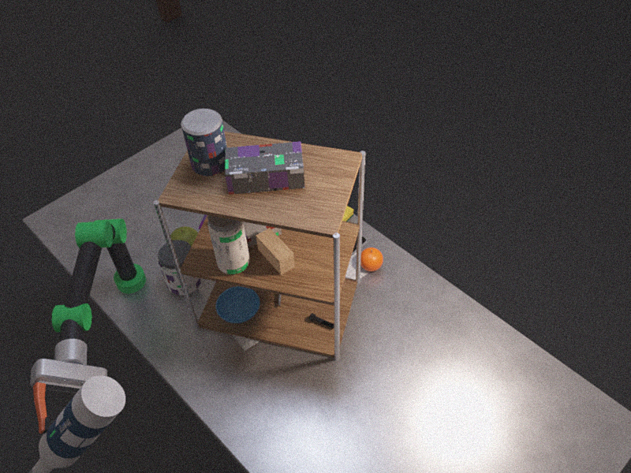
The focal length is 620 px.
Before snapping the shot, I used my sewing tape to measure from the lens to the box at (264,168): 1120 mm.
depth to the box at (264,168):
1120 mm
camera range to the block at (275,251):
1273 mm
